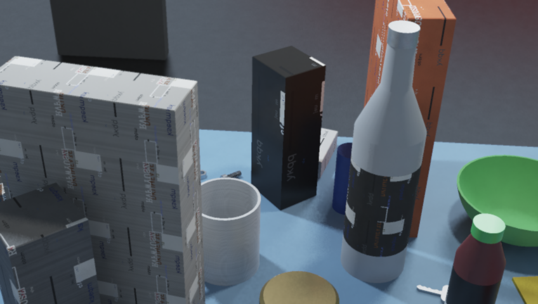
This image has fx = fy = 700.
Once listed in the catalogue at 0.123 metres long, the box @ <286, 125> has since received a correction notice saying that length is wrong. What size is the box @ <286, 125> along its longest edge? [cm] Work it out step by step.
Distance from the camera ≈ 89.6 cm
Edge pixels: (282, 209), (290, 46)
Apparent span = √((290 - 282)² + (209 - 46)²) = 163 px
Physical span = distance from the camera · apparent span / focal length = 89.6 · 163 / 700 = 20.9 cm
